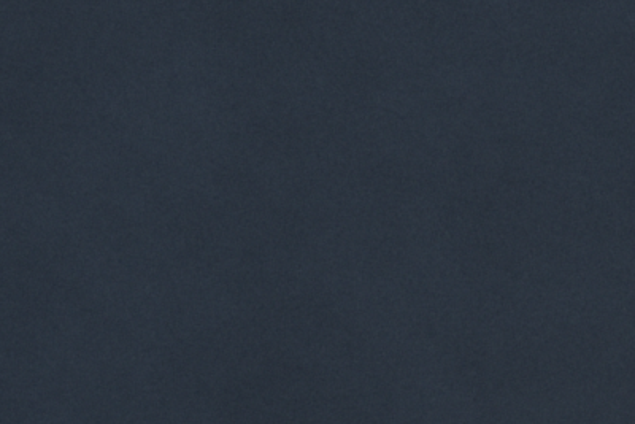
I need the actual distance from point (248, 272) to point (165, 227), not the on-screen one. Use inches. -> 1.1
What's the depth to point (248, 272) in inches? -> 24.2
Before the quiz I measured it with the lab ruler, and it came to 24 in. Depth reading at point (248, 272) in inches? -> 24
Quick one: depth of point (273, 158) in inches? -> 23.1
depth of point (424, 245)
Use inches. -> 23
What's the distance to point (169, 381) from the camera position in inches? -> 25.2
